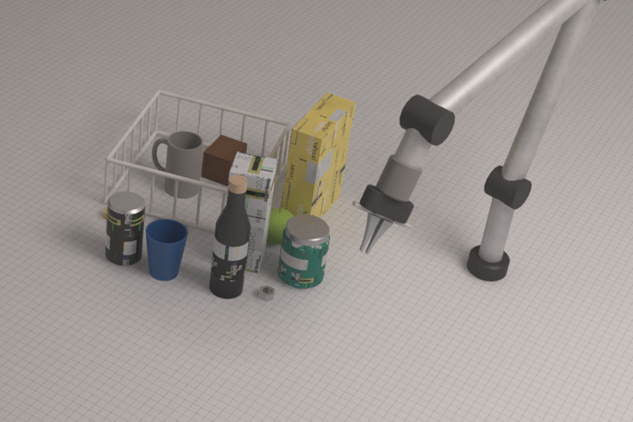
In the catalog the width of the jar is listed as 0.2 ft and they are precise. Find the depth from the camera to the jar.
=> 5.7 ft
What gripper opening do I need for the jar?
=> 0.2 ft
